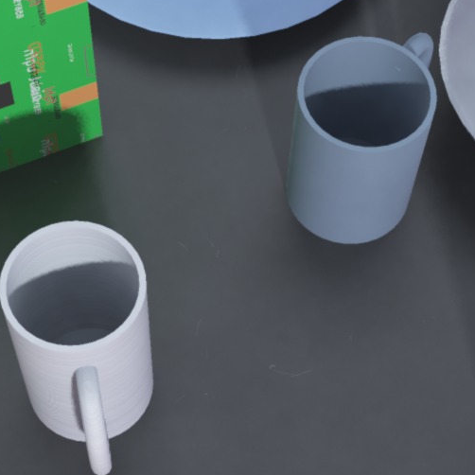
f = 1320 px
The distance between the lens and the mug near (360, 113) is 74 cm.
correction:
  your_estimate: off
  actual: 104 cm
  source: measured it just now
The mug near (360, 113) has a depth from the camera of 104 cm.
